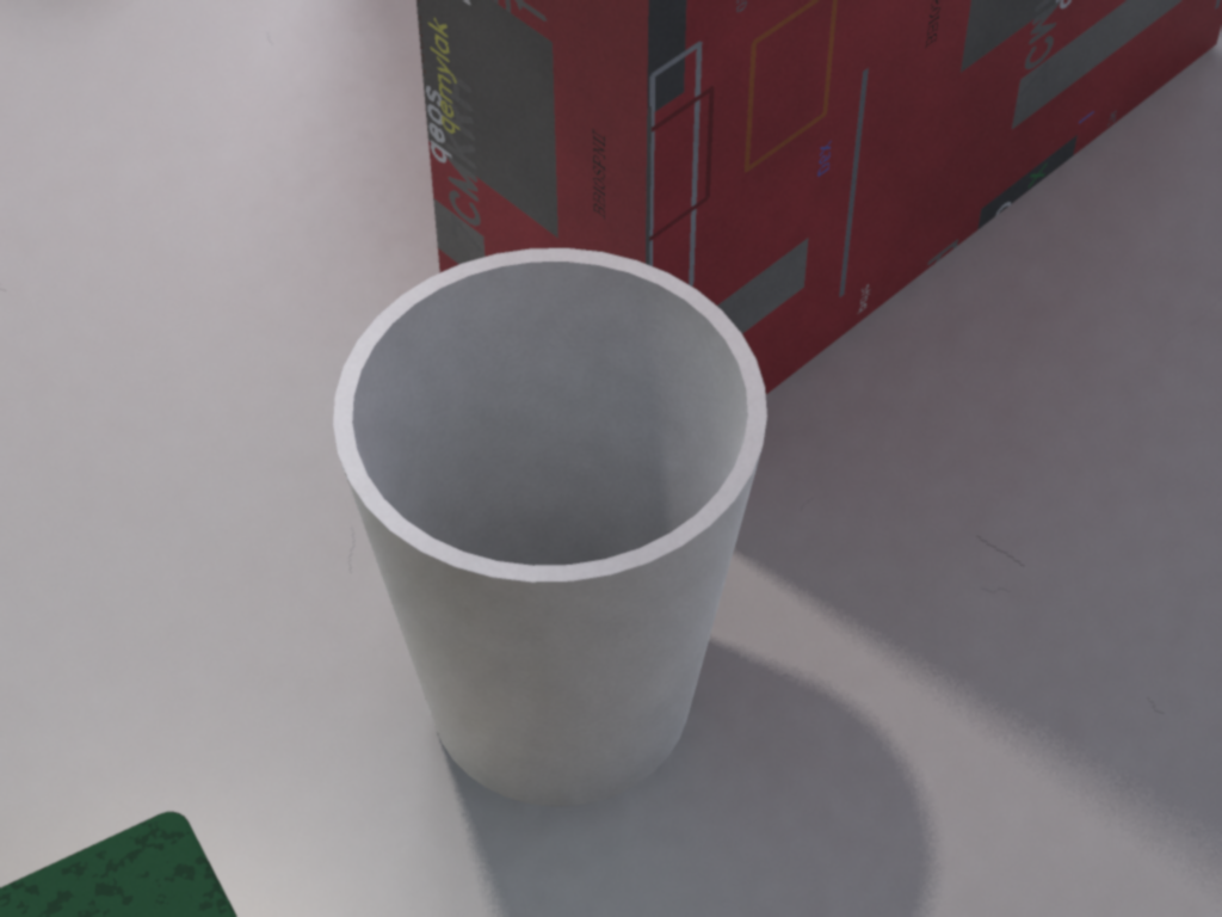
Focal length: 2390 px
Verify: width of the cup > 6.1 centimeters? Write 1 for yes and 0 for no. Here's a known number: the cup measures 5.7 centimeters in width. 0
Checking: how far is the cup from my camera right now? 38.1 centimeters
